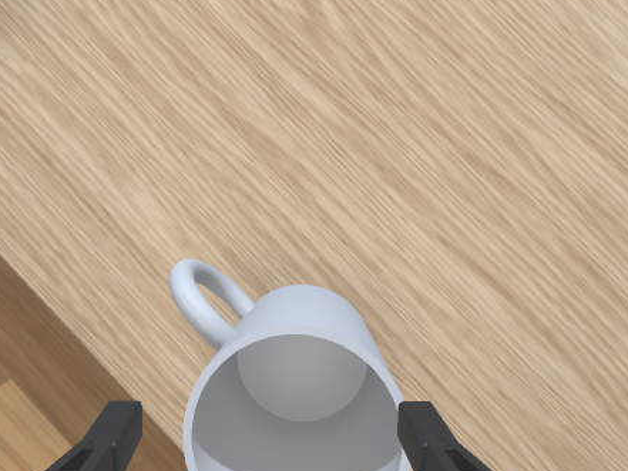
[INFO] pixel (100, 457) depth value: 10.2 cm
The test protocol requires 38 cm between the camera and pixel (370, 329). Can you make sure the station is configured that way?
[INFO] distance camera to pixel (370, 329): 26 cm
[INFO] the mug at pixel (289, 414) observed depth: 25.7 cm
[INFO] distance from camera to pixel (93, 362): 41.9 cm
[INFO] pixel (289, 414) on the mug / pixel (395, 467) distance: 10.3 cm
